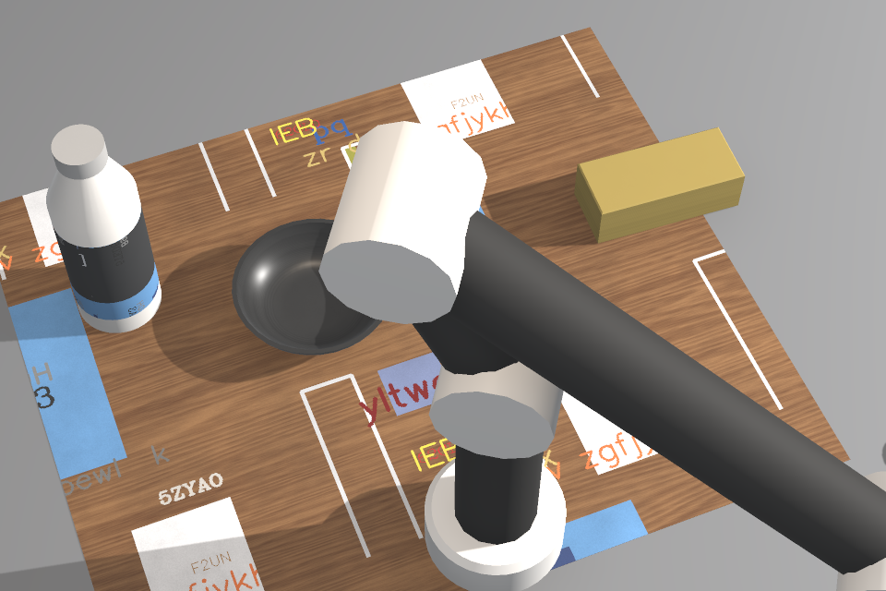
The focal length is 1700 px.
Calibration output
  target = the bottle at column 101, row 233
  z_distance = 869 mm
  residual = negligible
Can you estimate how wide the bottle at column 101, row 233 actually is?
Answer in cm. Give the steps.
Distance from the camera ≈ 86.9 cm (from the question)
Endpoints: (57, 239), (143, 217)
Apparent span = √((143 − 57)² + (239 − 217)²) = 89 px
Real span = distance from the camera × apparent span ÷ focal length = 86.9 × 89 ÷ 1700 = 4.5 cm
